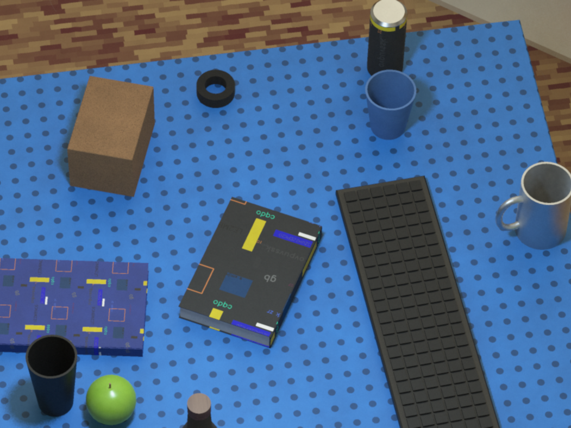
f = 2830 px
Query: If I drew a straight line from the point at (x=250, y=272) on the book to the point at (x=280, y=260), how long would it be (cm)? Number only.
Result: 5
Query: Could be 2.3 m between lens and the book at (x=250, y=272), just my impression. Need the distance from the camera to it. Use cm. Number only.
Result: 391
